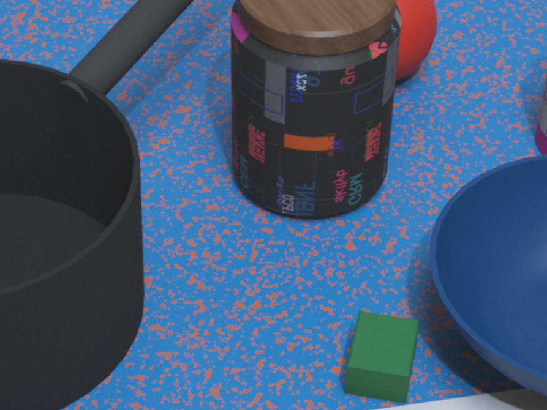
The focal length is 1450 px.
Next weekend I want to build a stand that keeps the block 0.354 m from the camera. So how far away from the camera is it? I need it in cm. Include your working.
Real span: about 3.0 cm
Edges: (350, 351), (412, 361)
Span in pixels = sqrt((412 - 350)^2 + (361 - 351)^2) = 63 px
Distance = focal length * real span / span in pixels = 1450 * 3.0 / 63 = 69.0 cm
